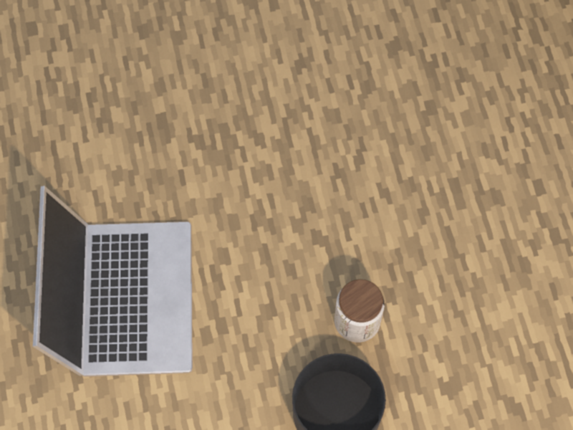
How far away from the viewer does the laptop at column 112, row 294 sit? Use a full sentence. The distance from the camera to the laptop at column 112, row 294 is 242 cm.
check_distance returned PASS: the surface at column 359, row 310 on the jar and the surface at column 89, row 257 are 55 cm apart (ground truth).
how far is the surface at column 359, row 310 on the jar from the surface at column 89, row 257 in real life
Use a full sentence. From the surface at column 359, row 310 on the jar to the surface at column 89, row 257 it is 55 cm.
